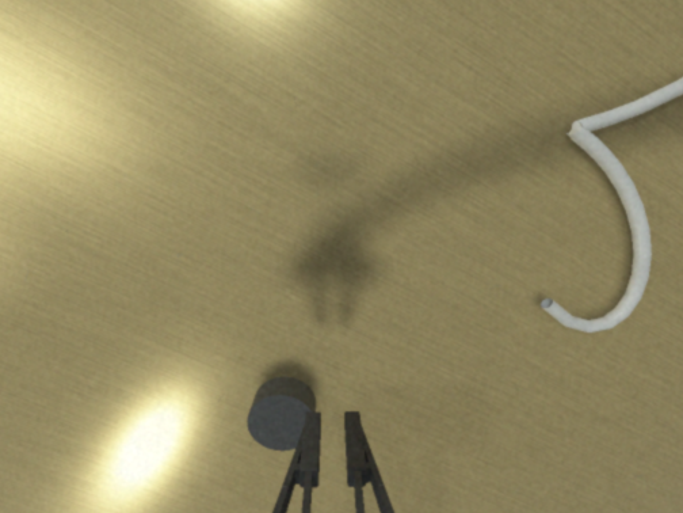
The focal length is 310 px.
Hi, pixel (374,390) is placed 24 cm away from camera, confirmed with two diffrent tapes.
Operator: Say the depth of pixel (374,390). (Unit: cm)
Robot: 24 cm
